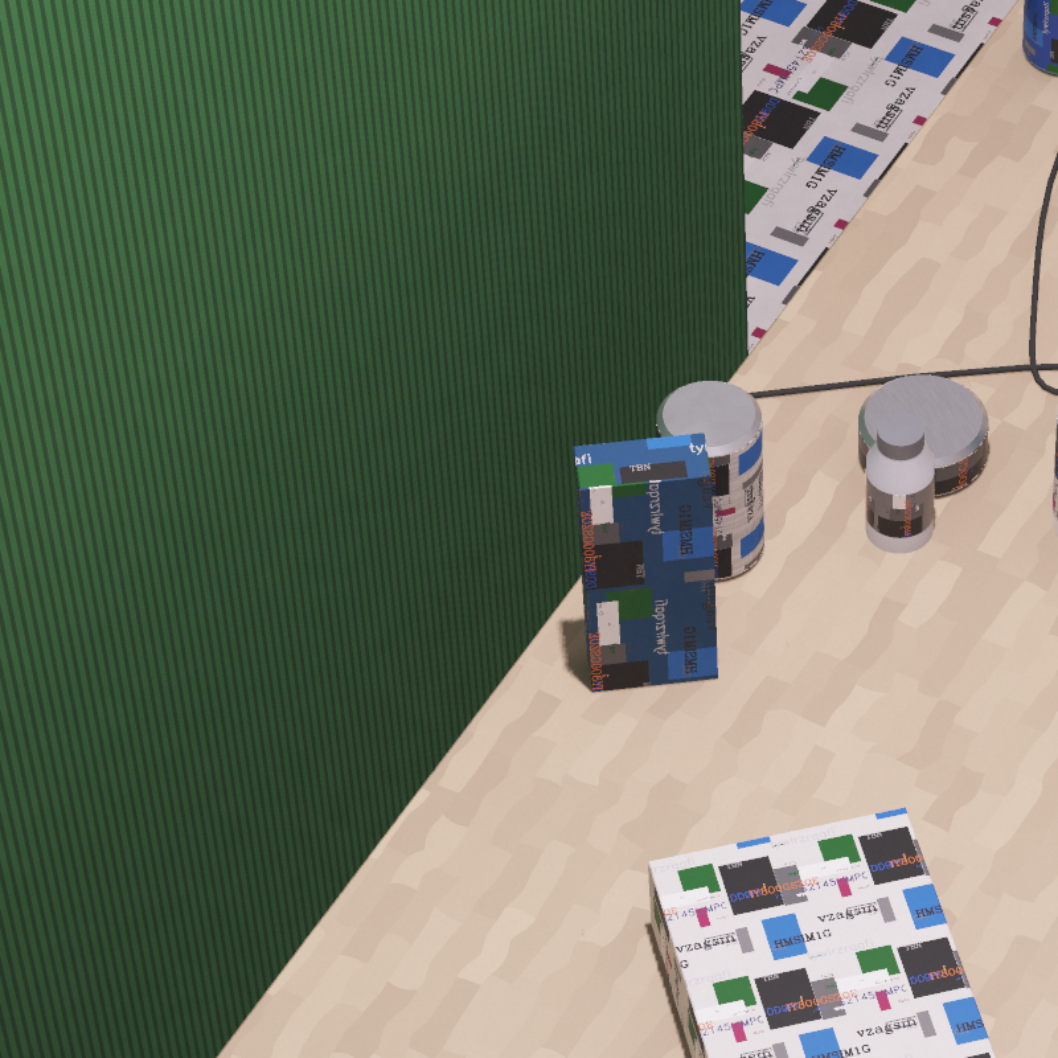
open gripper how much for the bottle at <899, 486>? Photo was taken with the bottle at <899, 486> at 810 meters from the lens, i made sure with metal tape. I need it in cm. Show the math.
810 meters can't be right, so I'll go by the picture.
Distance ≈ 279.1 cm
Edges: (866, 482), (933, 484)
Span in pixels = sqrt((933 - 866)^2 + (484 - 482)^2) = 67 px
Focal length ≈ 4400 px
Physical span = distance * span in pixels / focal length = 279.1 * 67 / 4400 = 4.2 cm
